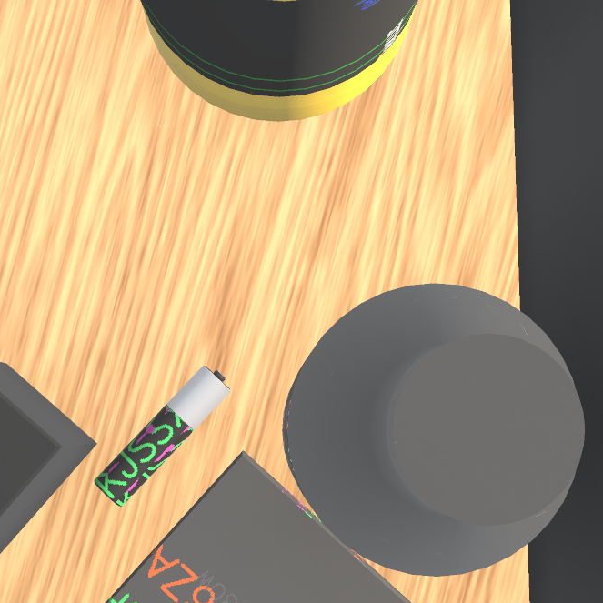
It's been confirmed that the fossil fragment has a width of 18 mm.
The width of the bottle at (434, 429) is 59 mm.
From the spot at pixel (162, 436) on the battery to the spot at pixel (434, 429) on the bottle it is 227 mm.
